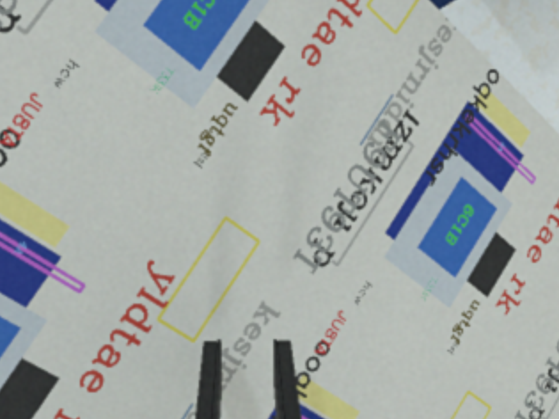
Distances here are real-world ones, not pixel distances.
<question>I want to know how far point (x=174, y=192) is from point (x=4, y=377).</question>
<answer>56 mm.</answer>
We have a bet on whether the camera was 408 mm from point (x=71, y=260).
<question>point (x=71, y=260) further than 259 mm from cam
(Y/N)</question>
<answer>N.</answer>
